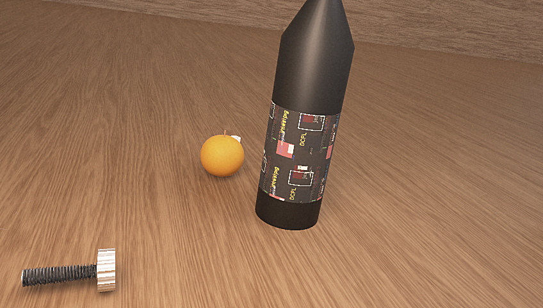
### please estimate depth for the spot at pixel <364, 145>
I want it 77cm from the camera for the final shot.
Maybe 90cm.

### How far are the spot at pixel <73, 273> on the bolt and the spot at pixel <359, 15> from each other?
About 362cm apart.

